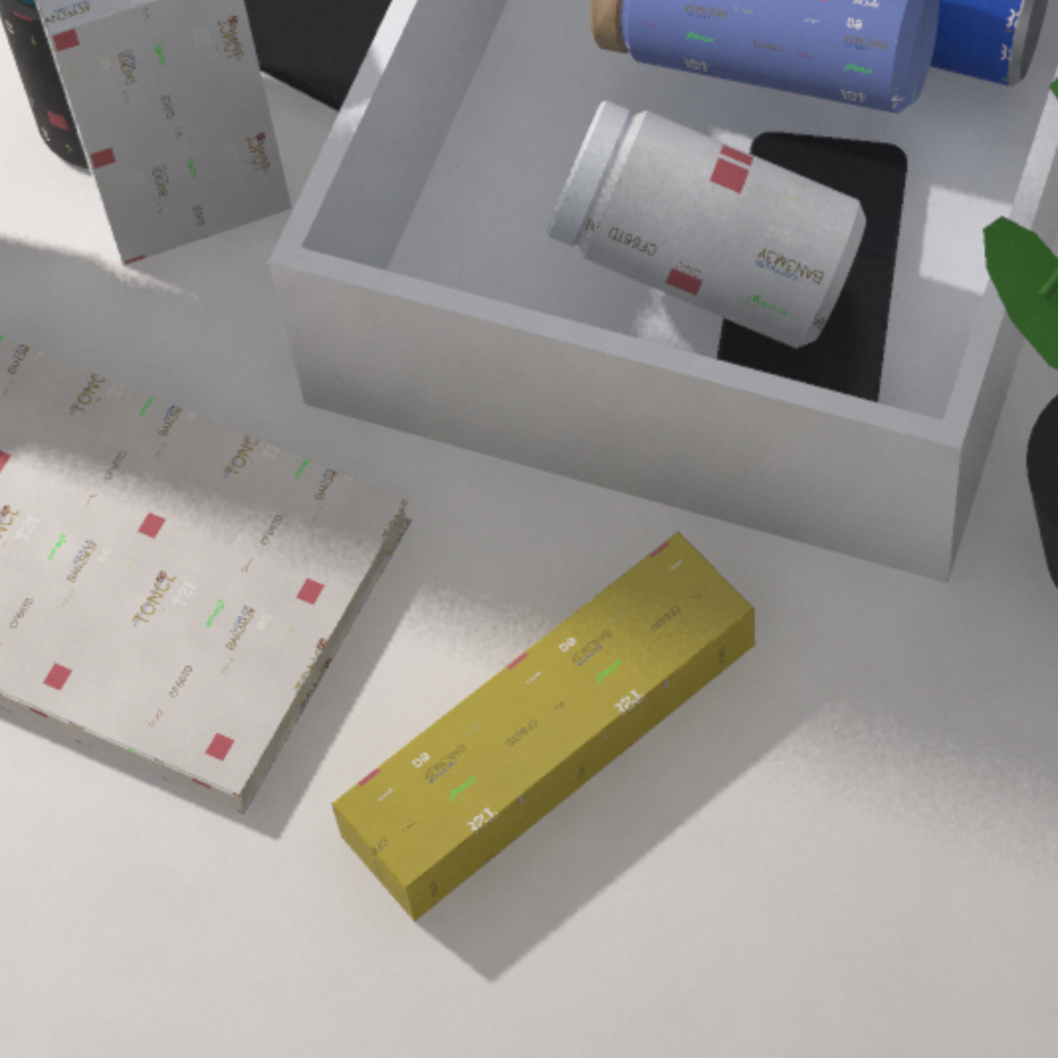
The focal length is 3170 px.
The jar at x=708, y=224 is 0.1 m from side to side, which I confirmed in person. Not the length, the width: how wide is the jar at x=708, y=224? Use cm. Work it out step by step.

Physical span ≈ 10.0 cm (given)
There's nothing to calculate: the width is 10.0 cm.
